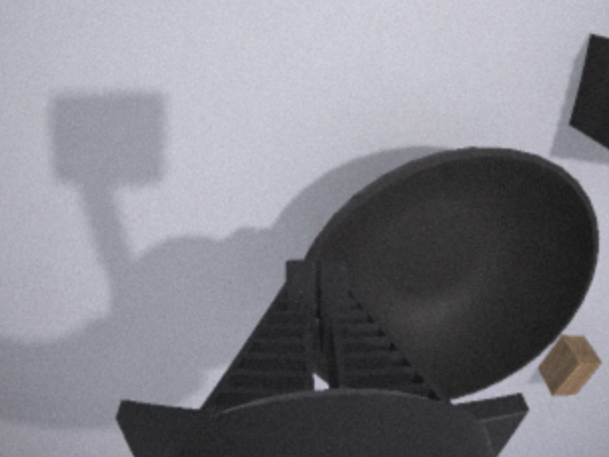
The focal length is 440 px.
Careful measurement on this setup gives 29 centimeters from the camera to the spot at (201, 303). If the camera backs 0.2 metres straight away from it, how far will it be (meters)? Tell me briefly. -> That would be 0.49 metres.
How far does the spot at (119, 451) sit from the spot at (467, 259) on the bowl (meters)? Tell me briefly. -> The spot at (467, 259) on the bowl and the spot at (119, 451) are 0.398 metres apart.
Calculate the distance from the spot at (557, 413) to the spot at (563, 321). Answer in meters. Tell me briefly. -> The spot at (557, 413) and the spot at (563, 321) are 0.241 metres apart.
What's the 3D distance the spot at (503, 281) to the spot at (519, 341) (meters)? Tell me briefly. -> A string stretched from the spot at (503, 281) to the spot at (519, 341) would measure 0.042 metres.
